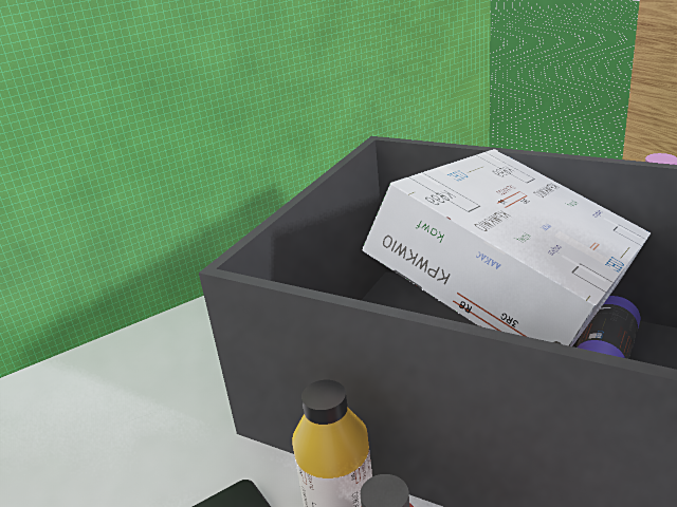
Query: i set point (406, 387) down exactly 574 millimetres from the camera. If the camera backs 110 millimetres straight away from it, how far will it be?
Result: That comes to 684 millimetres.
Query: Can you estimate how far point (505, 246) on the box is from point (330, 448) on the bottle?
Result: I get 213 millimetres.
